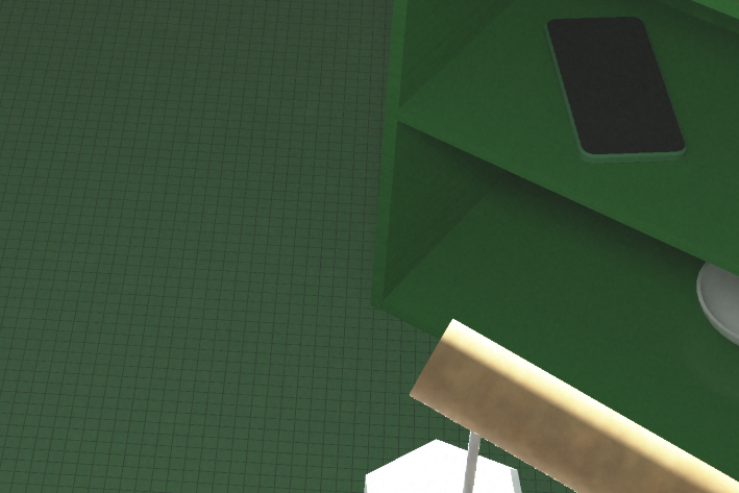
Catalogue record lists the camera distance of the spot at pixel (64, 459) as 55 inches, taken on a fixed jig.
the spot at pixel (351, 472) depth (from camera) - 55.2 inches
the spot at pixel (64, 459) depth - 55 inches
